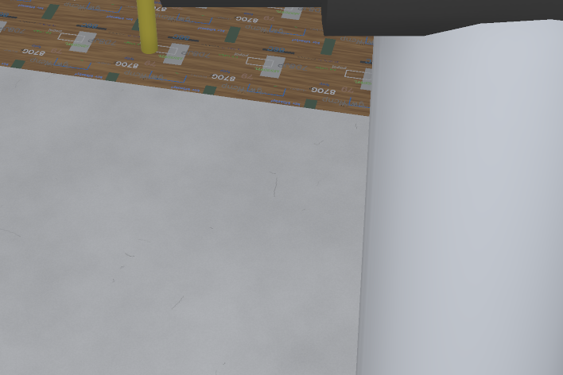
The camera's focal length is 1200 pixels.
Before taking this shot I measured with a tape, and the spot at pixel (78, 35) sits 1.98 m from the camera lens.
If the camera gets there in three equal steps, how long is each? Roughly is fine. 0.66 m
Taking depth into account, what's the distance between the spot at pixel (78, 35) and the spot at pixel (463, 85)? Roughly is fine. around 1.81 m
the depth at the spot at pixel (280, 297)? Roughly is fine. around 0.59 m
